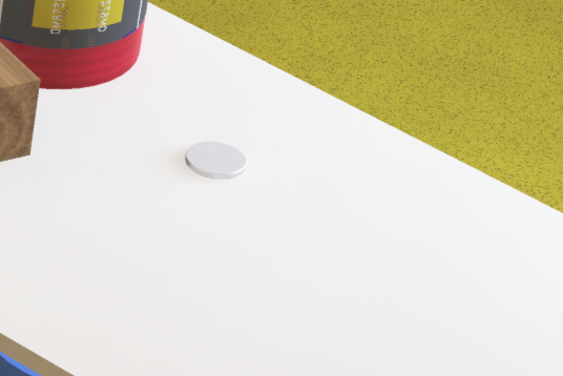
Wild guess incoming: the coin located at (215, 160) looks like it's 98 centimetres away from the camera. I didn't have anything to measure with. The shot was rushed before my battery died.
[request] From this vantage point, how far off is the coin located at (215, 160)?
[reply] 112.4 centimetres
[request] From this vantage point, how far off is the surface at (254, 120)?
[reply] 115.2 centimetres
